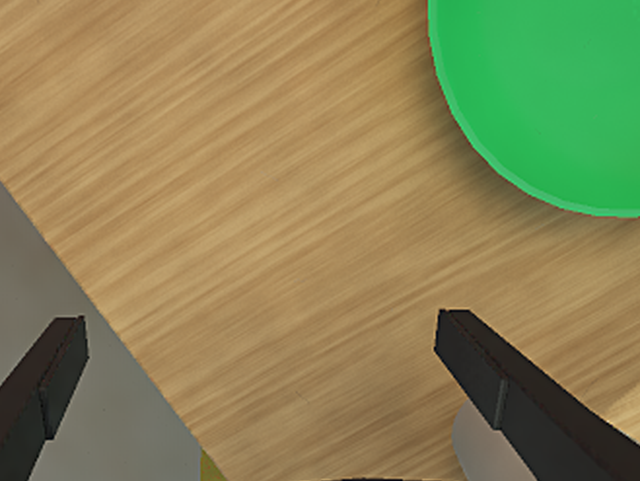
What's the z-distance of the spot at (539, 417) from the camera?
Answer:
Around 10.8 cm.
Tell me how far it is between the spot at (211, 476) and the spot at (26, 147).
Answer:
Around 109.8 cm.
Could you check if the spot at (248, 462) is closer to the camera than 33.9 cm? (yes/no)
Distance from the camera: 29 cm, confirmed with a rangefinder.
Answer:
Yes.
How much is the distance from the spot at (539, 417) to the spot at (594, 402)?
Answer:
Around 23.7 cm.
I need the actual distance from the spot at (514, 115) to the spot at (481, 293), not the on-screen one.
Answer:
Around 8.5 cm.
